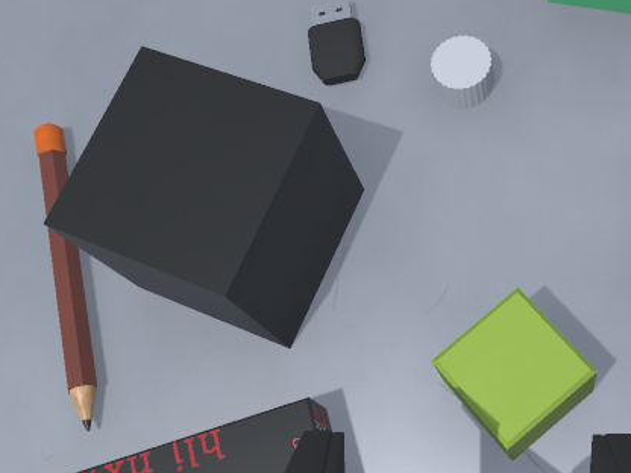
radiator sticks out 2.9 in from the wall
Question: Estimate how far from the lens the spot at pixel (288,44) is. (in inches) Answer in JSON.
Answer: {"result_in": 12.3}

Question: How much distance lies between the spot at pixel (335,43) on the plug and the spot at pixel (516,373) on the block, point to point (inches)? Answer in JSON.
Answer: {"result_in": 5.4}

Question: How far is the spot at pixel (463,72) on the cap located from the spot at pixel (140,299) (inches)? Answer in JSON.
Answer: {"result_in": 5.1}

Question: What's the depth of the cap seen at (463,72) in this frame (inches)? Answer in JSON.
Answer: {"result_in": 10.9}

